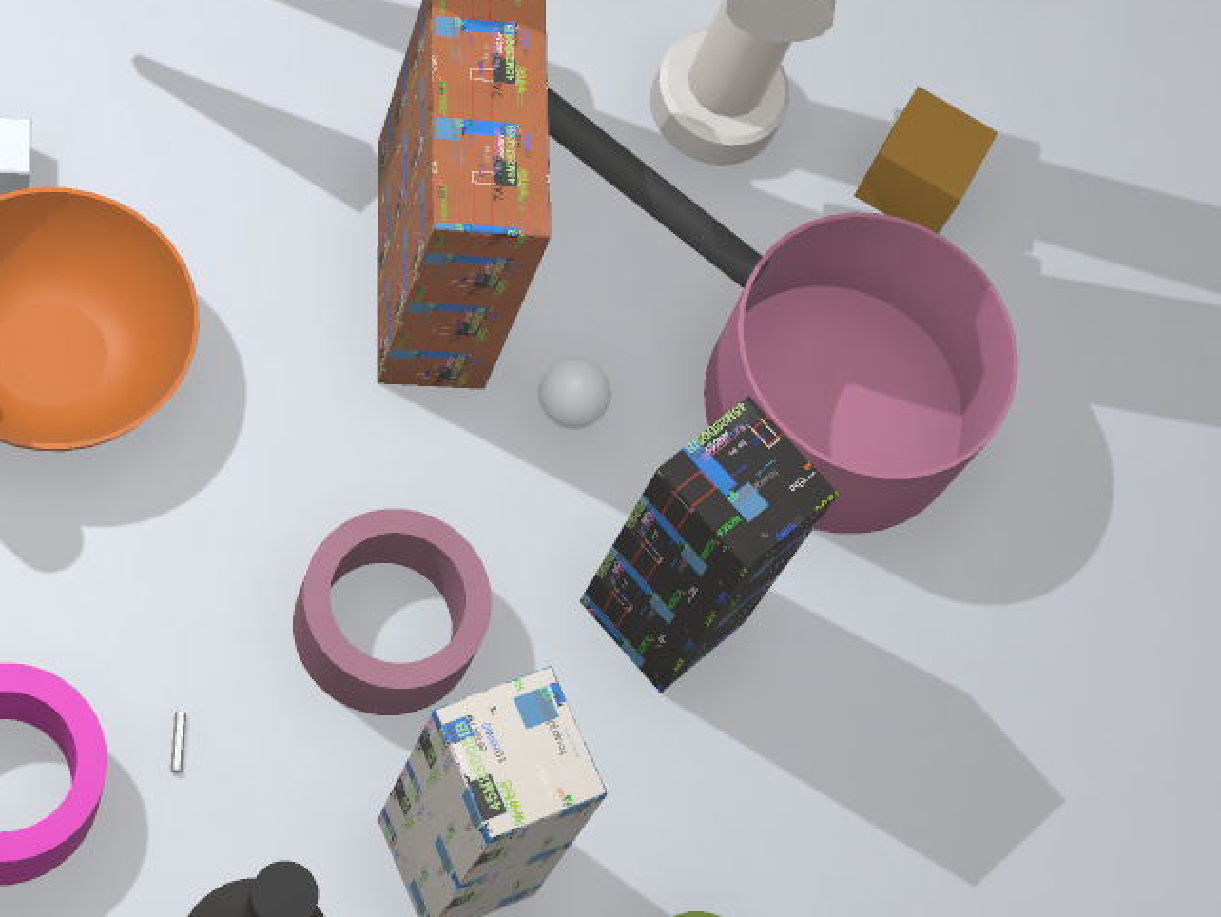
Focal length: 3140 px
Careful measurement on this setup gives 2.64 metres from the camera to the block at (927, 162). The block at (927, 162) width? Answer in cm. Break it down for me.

Depth = 264.0 cm, as given
Endpoints: (887, 141), (967, 188)
Span in pixels = sqrt((967 - 887)^2 + (188 - 141)^2) = 93 px
Actual span = depth * span in pixels / focal length = 264.0 * 93 / 3140 = 7.8 cm
